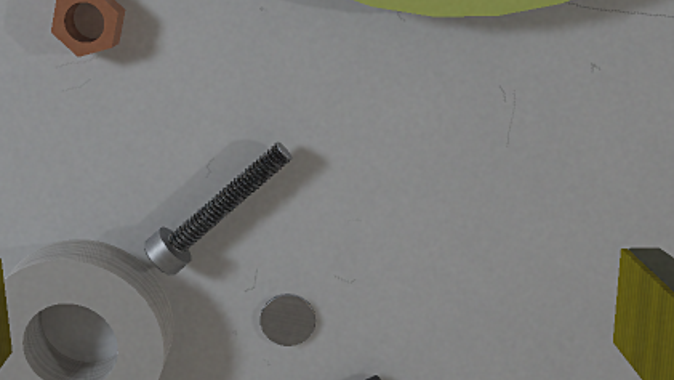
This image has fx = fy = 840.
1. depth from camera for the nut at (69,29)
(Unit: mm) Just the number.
259
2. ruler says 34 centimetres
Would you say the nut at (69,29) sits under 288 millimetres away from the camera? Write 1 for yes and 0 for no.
0
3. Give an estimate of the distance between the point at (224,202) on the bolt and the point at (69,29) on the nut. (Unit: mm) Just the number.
96
